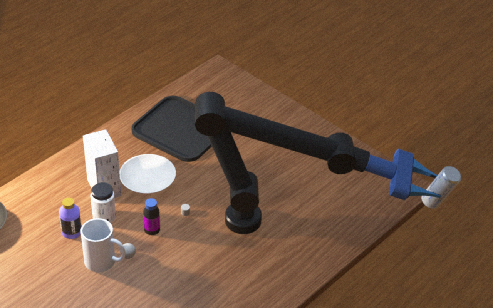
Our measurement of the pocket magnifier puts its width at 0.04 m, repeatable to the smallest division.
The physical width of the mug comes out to 0.09 m.
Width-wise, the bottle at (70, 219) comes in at 0.05 m.
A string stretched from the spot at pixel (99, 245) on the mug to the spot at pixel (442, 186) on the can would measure 0.88 m.
